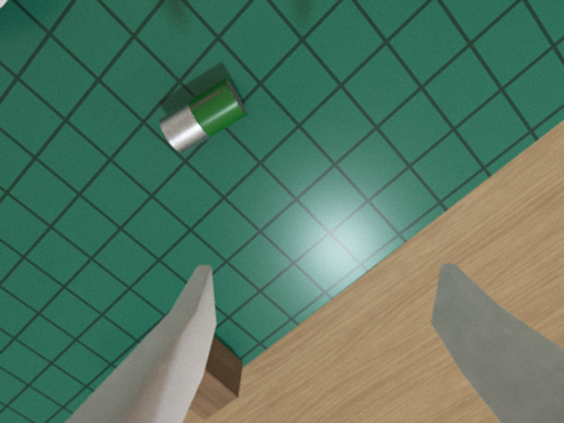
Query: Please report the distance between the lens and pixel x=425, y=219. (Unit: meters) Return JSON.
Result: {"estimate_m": 0.27}
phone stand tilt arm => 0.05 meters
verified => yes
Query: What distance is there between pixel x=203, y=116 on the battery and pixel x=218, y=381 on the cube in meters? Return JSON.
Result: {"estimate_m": 0.199}
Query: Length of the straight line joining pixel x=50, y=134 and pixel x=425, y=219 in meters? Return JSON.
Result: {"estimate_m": 0.277}
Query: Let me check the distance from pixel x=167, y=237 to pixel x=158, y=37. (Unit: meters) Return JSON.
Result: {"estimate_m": 0.14}
